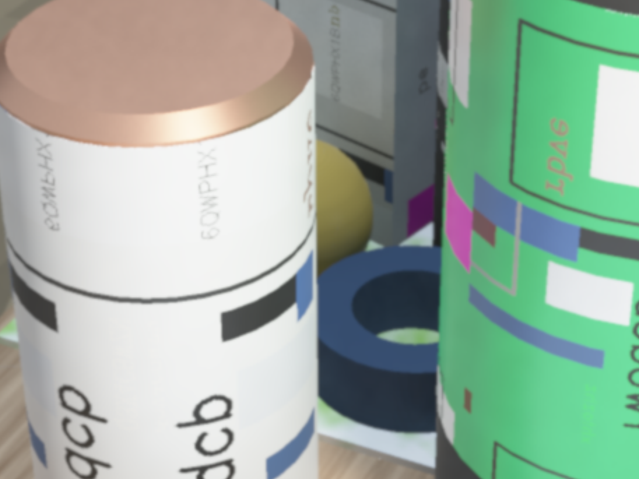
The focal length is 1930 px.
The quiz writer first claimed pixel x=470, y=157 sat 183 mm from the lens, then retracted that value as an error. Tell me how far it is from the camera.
About 366 mm.
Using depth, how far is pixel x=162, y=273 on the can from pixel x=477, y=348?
About 64 mm.
